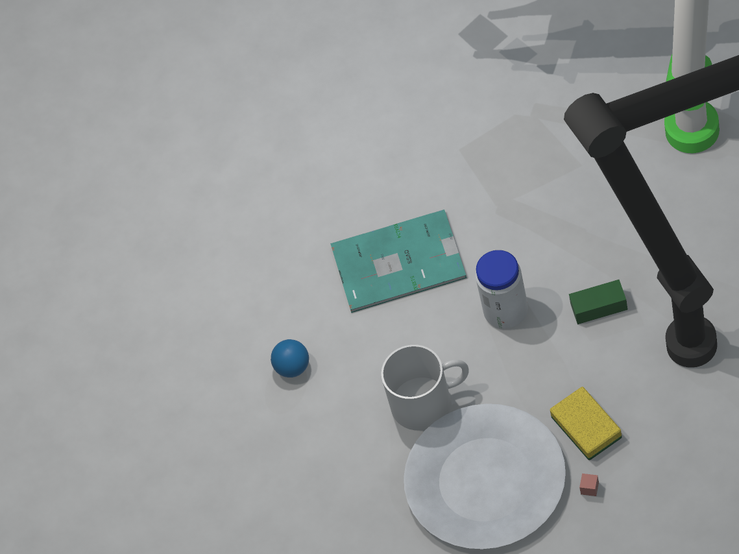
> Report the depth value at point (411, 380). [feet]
Roughly 14.5 ft
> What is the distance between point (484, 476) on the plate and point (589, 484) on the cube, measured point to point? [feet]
Roughly 0.5 ft
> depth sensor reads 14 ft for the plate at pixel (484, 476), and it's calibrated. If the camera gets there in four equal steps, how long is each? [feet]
3.5 ft
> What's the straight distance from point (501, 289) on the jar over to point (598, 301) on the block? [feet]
Roughly 0.5 ft
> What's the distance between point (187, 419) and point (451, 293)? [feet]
Roughly 1.4 ft
